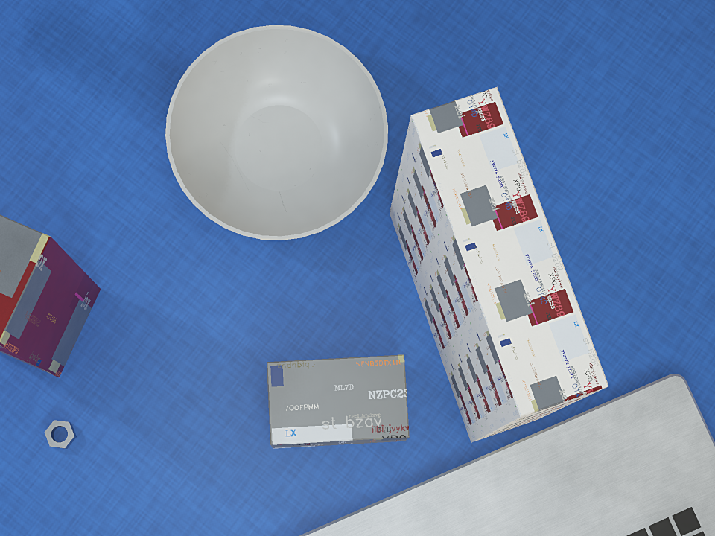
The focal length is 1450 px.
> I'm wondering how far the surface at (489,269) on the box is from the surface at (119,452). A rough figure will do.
around 38cm
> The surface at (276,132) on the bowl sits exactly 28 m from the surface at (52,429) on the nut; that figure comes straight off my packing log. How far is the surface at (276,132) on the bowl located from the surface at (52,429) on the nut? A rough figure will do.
28 m can't be right. It looks like about 28cm.
